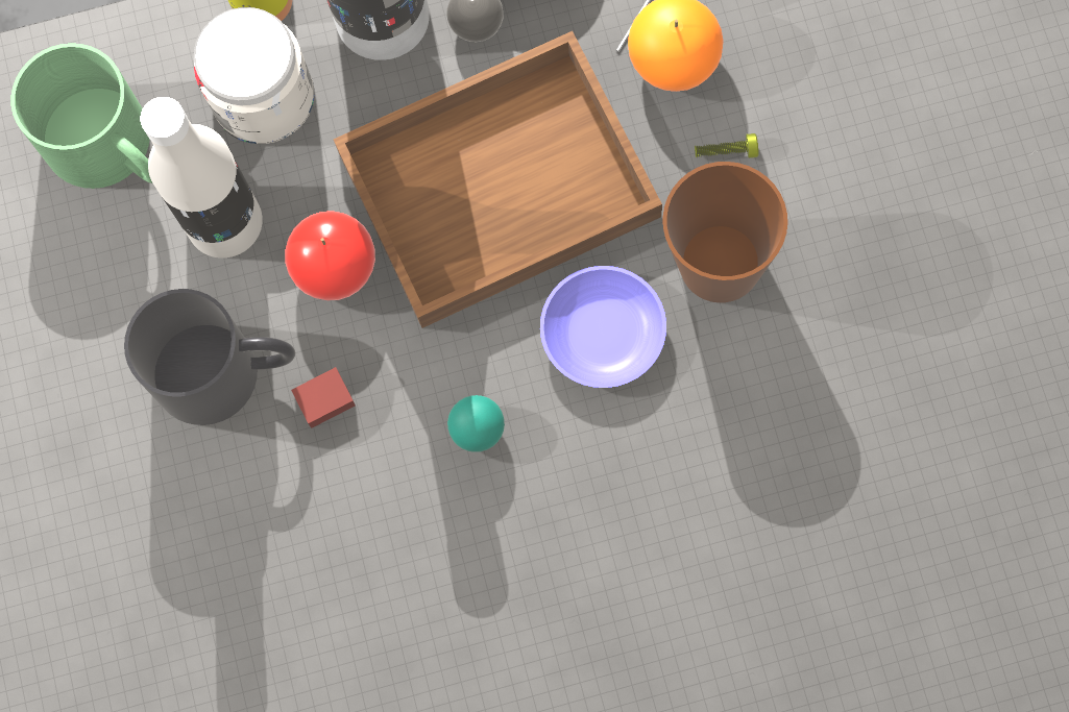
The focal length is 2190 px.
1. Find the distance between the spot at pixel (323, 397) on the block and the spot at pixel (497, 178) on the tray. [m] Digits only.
0.22
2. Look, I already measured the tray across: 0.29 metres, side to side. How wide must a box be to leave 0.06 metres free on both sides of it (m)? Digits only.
0.41
